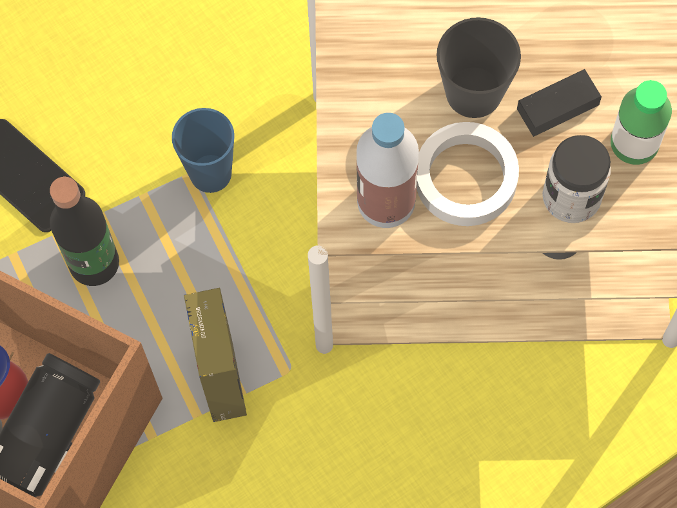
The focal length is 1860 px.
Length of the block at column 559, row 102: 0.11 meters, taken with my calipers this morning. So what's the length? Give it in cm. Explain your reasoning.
Physical span = 11.0 cm, as given
So the length is 11.0 cm.
